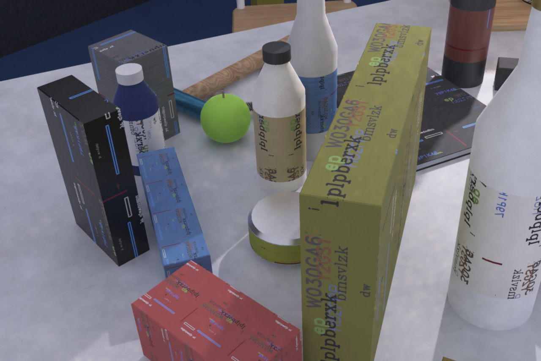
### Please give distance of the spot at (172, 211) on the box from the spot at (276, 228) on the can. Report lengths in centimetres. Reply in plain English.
Taking depth into account, the spot at (172, 211) on the box and the spot at (276, 228) on the can are 11 cm apart.

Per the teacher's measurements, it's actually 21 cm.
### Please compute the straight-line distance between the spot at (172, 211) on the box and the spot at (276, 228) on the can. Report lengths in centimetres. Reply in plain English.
Measured in 3D, the distance from the spot at (172, 211) on the box to the spot at (276, 228) on the can is 21 cm.

